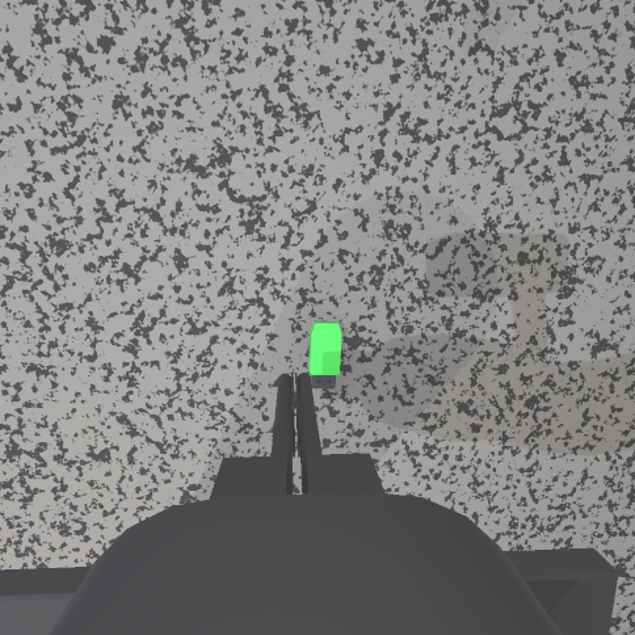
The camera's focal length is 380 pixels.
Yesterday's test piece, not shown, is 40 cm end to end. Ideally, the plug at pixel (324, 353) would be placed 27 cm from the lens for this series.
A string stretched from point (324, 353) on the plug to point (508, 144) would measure 15 cm.
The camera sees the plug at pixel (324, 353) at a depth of 21 cm.
